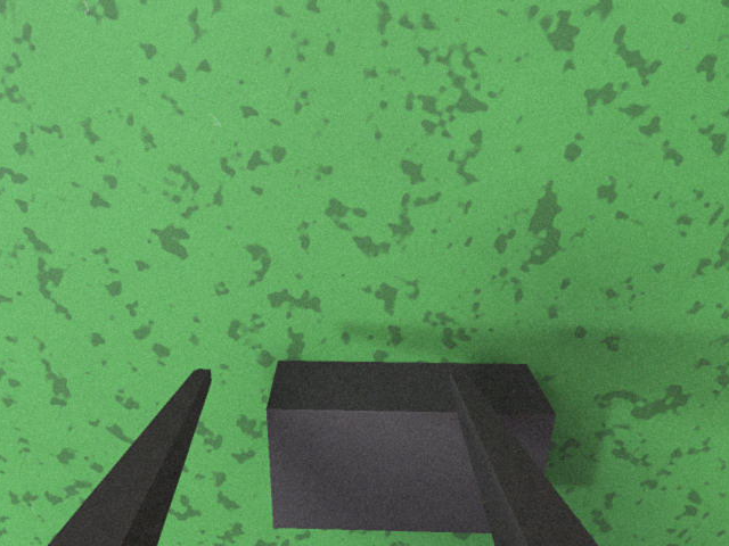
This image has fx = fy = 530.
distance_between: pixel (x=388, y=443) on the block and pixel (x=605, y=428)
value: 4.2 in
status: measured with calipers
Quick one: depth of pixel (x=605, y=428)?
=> Measured from the camera, pixel (x=605, y=428) is 9.5 in away.
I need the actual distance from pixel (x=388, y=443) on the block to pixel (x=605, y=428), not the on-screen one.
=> The Euclidean distance from pixel (x=388, y=443) on the block to pixel (x=605, y=428) measures 4.2 in.
